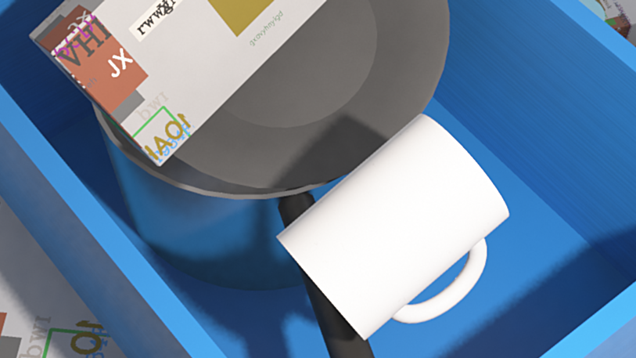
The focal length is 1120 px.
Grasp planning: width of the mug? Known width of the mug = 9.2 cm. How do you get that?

True size ~ 9.2 cm, as given
No estimate is needed, so the answer is 9.2 cm.
